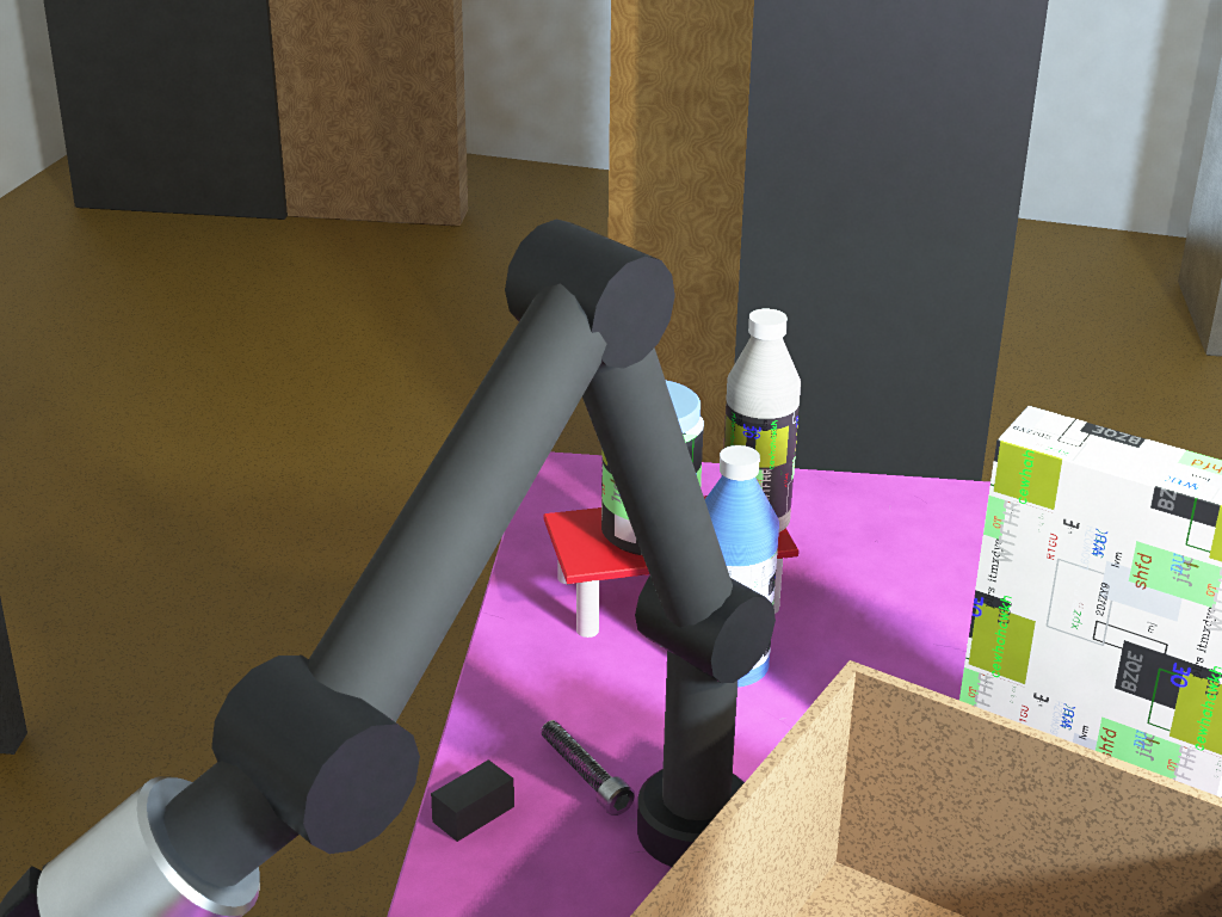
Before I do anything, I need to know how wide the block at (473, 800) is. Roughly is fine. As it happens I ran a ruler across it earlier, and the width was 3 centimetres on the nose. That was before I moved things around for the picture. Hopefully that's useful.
3 centimetres
